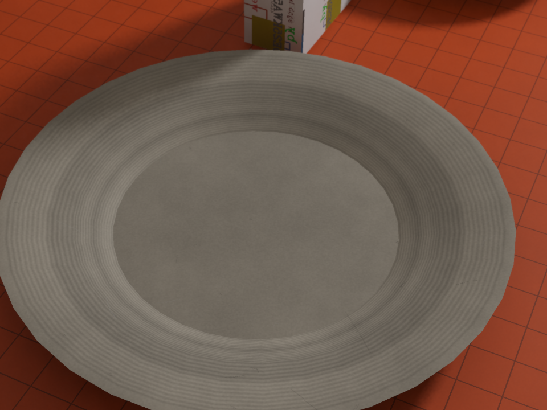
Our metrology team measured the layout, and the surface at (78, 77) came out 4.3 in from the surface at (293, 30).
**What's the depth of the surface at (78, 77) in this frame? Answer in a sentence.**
That's 19.1 in.

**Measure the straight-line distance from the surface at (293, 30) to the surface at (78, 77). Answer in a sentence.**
It comes to 4.3 in.

